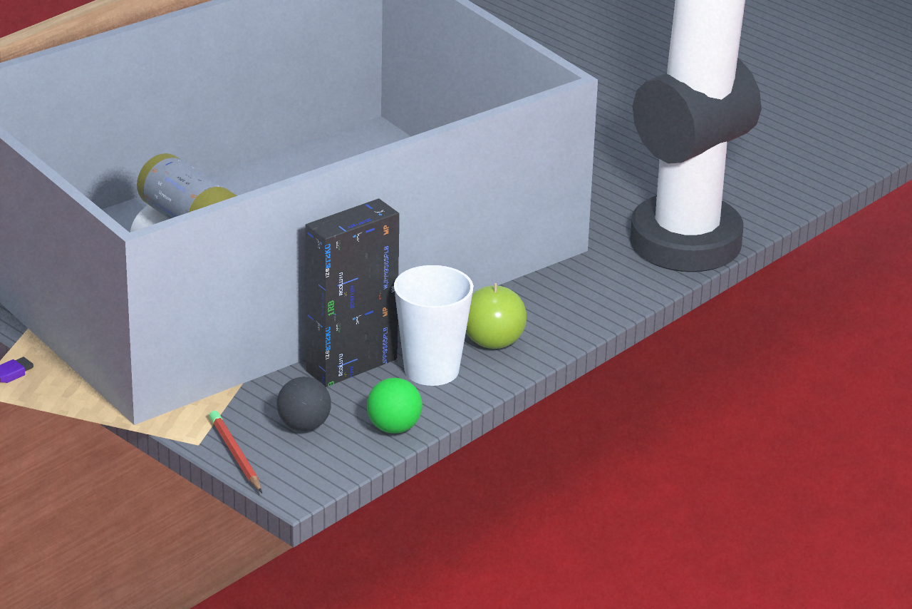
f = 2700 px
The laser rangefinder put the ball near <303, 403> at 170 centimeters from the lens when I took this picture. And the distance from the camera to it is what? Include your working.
Distance from the camera ≈ 170.0 cm (your figure)
So the depth is 170.0 cm.
